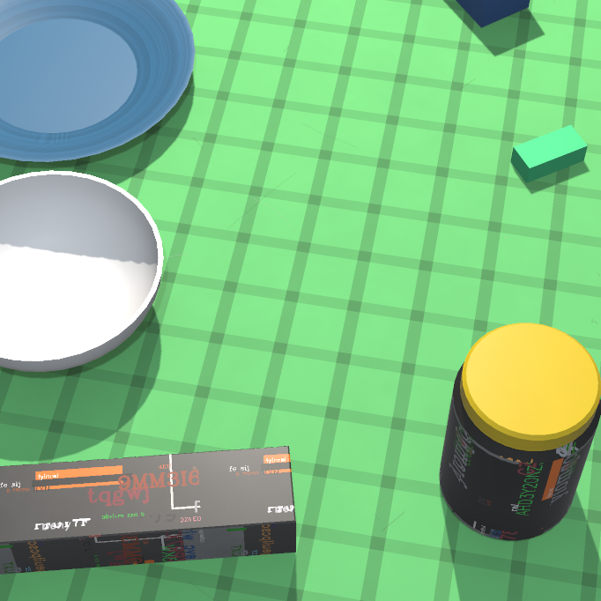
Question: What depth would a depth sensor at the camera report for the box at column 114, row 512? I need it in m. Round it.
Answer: 0.81

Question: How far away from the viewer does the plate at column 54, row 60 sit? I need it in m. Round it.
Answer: 1.05

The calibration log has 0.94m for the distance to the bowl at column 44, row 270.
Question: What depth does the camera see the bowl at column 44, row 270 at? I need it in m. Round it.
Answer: 0.94

